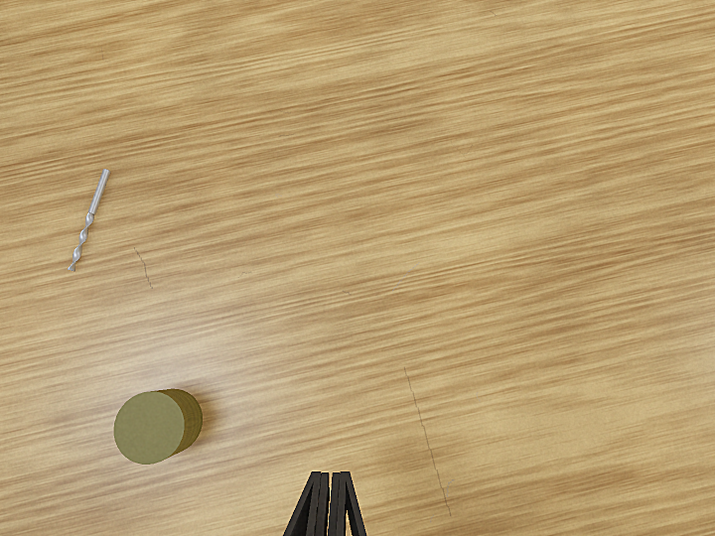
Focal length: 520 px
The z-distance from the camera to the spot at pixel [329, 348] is 0.239 m.
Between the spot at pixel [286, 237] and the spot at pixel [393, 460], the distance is 0.113 m.
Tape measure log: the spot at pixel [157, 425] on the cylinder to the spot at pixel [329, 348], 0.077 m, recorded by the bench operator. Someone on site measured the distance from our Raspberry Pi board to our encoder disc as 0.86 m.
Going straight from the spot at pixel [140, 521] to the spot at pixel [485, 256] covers 0.191 m.
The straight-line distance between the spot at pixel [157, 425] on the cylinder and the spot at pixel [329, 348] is 0.077 m.
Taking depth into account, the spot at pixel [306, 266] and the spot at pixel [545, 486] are 0.143 m apart.
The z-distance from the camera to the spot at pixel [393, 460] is 0.227 m.
